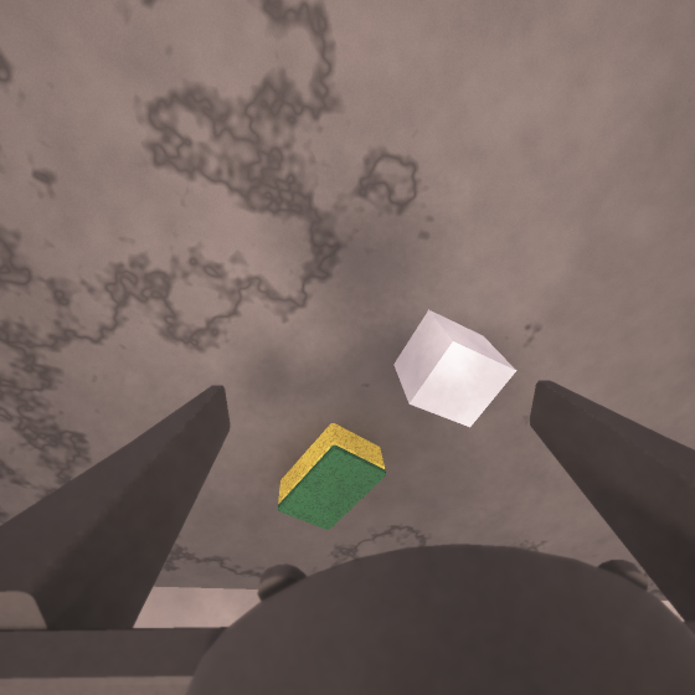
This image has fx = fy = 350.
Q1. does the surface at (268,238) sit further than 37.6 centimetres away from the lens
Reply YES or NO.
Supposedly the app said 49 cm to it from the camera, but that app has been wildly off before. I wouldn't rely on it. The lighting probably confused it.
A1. NO

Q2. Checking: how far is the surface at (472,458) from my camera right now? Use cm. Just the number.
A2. 34.1

